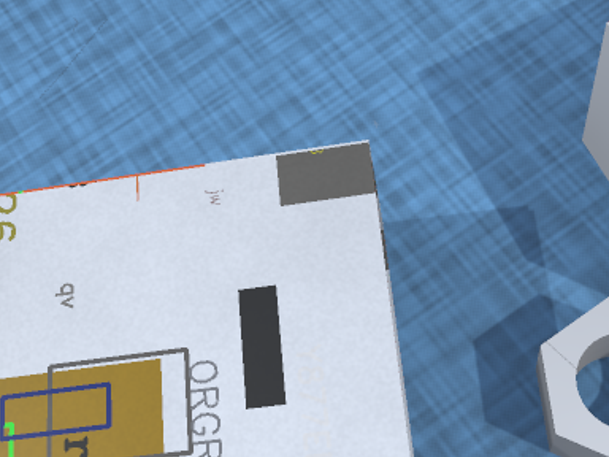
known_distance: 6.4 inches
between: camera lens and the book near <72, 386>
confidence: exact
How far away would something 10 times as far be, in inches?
64 inches

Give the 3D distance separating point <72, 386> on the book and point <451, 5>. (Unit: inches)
4.5 inches

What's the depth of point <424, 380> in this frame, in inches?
7.5 inches

